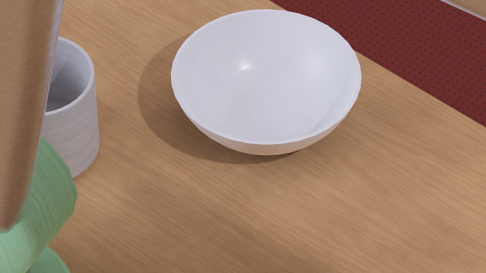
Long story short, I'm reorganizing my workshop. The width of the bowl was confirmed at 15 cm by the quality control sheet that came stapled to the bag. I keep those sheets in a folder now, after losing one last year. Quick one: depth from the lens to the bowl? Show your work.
True size: about 15.0 cm (given)
Edges: (172, 82), (360, 82)
Size in pixels = 360 - 172 = 188 px
Focal length: about 2040 px
Distance from the camera = focal length * true size / size in pixels = 2040 * 15.0 / 188 = 162.8 cm
